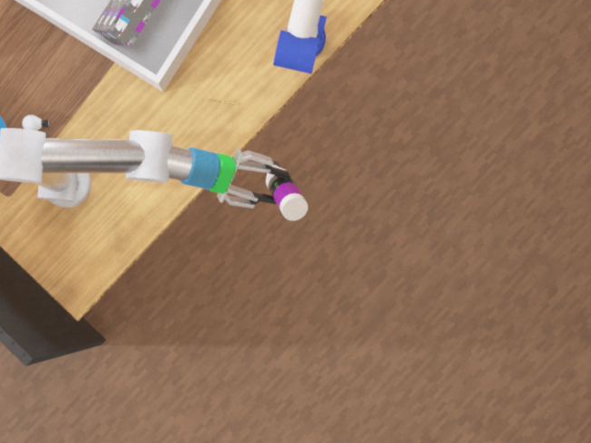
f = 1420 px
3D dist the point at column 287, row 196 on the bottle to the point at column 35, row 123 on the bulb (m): 0.67
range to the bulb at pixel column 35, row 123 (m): 2.91
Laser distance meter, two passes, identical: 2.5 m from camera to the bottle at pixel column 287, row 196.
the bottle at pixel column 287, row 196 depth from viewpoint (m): 2.5
